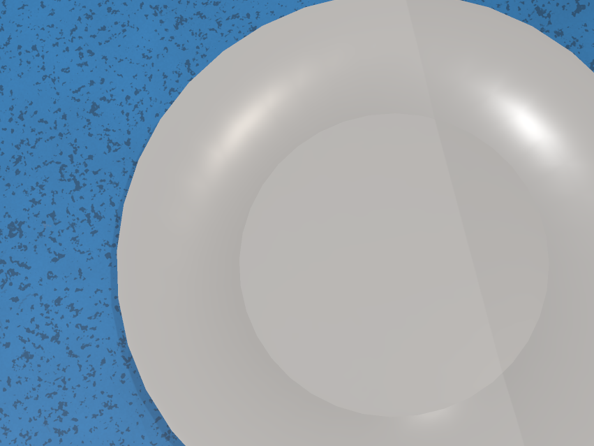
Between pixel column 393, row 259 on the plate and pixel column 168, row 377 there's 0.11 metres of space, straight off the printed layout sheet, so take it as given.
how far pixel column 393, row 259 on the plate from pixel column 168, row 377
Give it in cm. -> 11 cm
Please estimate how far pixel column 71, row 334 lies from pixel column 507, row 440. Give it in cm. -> about 19.6 cm
